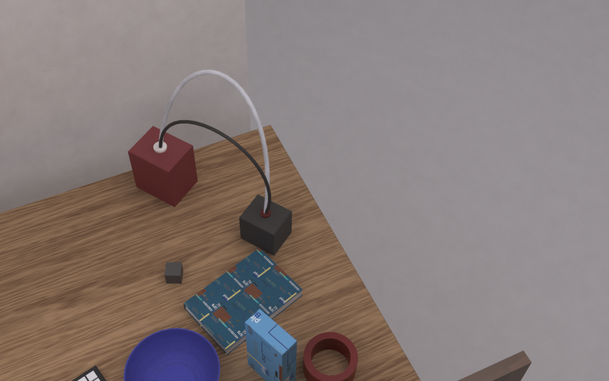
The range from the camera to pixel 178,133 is 2m.
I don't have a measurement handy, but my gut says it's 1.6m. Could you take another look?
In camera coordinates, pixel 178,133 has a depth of 2m.
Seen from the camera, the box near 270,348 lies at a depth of 1.3m.
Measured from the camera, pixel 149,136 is 1.7m away.
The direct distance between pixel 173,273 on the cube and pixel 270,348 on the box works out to 0.3m.
